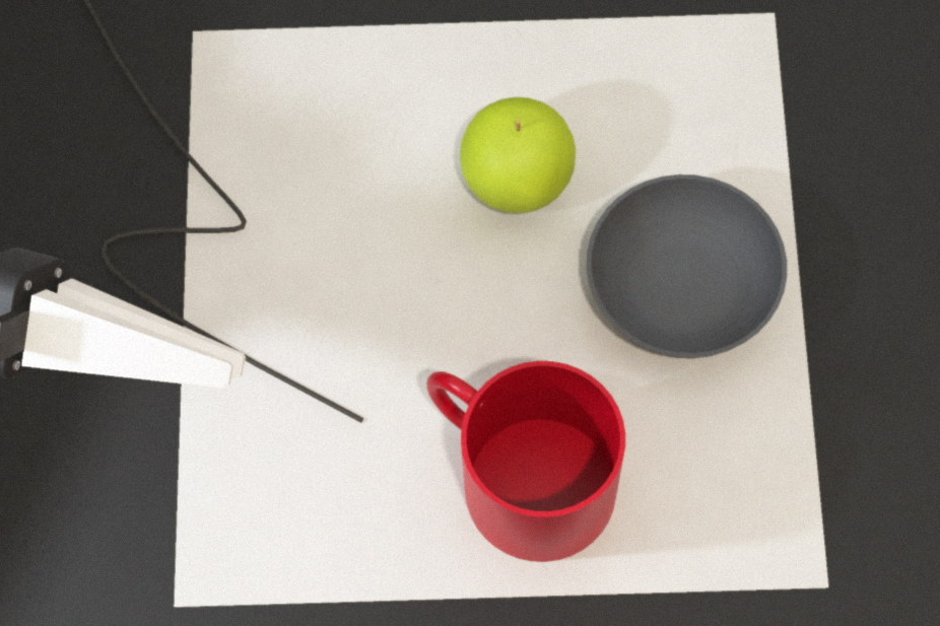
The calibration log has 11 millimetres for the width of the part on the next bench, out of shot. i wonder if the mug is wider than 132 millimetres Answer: no
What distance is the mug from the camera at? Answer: roughly 1090 millimetres
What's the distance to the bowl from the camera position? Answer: roughly 1131 millimetres
